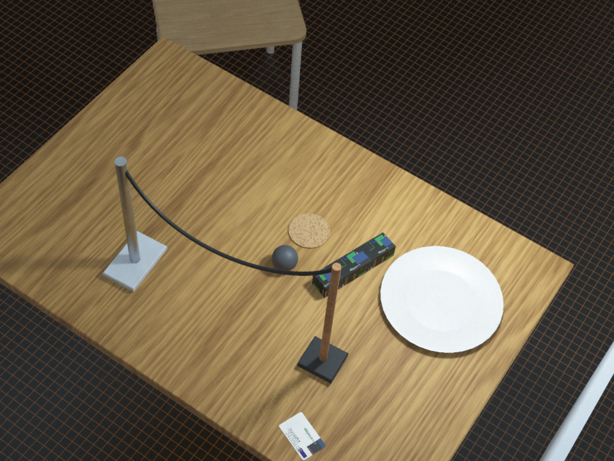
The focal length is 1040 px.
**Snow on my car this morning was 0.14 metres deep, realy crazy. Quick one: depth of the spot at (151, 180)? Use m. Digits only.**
2.33

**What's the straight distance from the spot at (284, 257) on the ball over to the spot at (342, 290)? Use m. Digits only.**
0.14

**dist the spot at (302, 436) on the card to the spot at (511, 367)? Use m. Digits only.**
1.18

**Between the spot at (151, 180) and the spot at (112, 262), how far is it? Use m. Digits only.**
0.24

